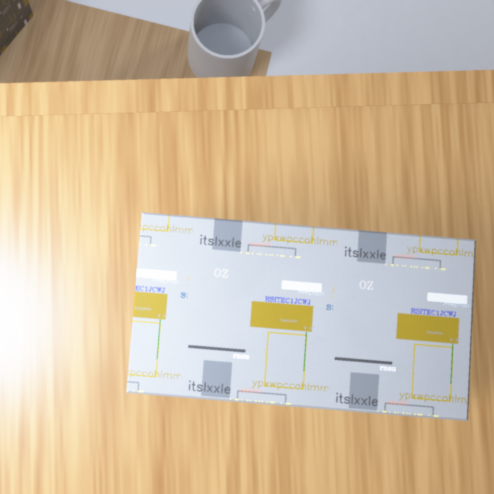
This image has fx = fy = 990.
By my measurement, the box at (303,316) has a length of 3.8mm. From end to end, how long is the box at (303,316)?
Roughly 130mm. The 3.8mm figure must have the wrong number or unit.

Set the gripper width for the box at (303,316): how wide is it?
70mm

